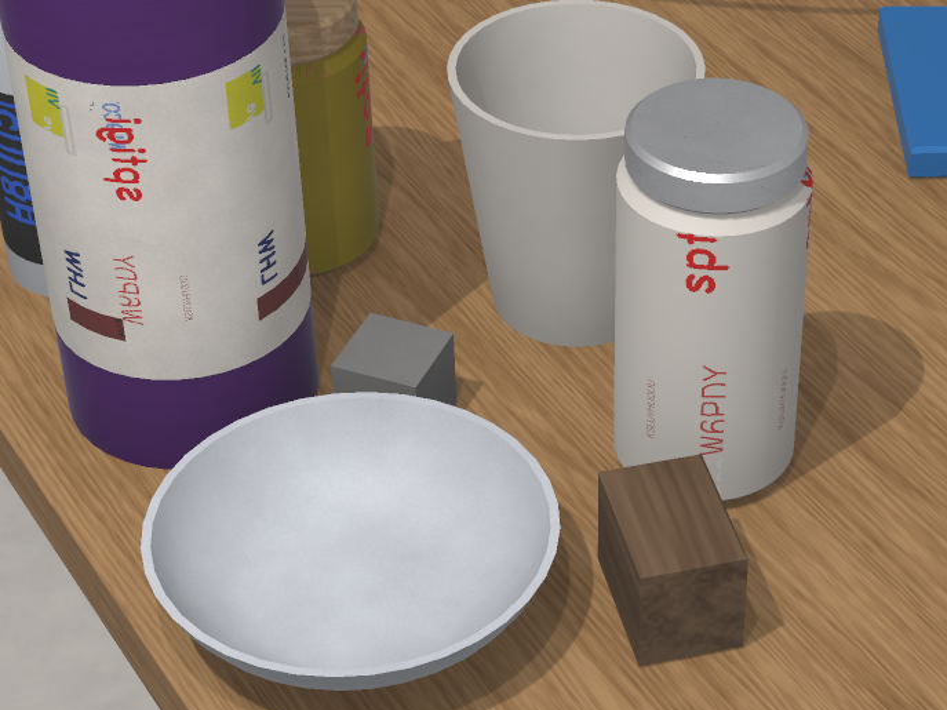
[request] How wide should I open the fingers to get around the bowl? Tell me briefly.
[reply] The bowl measures 12.9 cm across.
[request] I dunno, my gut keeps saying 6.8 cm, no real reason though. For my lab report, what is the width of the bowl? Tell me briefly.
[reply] Width-wise, the bowl comes in at 12.9 cm.
